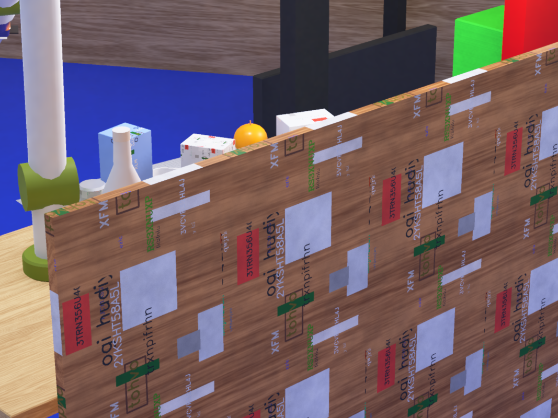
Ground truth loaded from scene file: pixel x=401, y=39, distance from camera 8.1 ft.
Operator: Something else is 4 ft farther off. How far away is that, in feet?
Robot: Going by the figure you gave, it's 12.1 ft.
